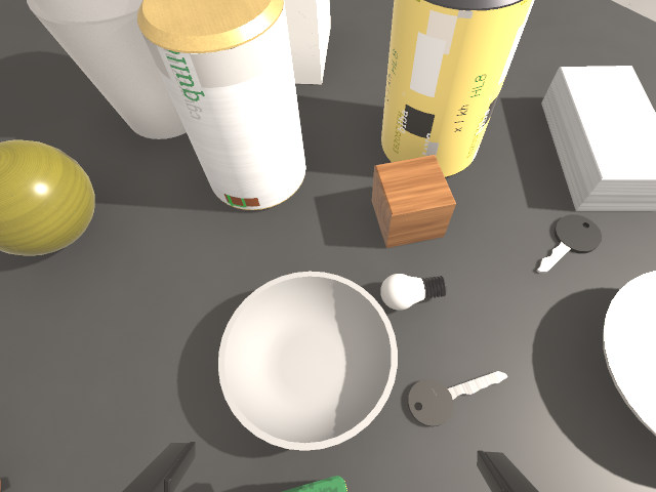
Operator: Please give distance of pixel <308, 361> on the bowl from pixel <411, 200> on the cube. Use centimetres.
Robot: about 10.3 centimeters
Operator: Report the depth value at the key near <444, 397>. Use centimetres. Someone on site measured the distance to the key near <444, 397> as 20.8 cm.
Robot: 20.8 centimeters
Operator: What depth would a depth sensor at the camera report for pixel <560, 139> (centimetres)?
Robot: about 28.2 centimeters
